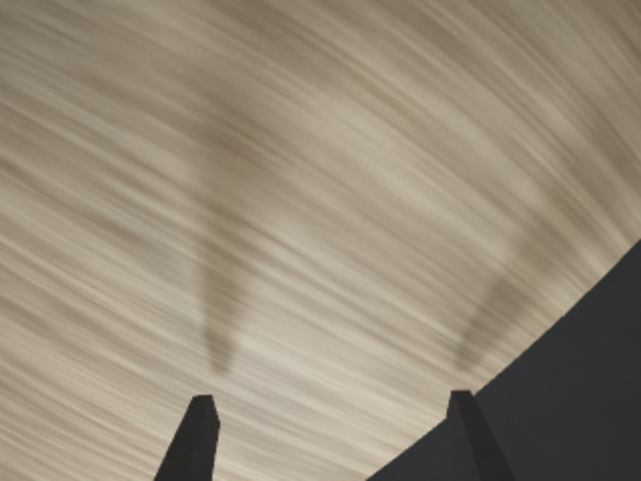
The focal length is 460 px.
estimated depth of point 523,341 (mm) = 110
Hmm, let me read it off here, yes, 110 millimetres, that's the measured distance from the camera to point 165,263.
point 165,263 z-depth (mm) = 110
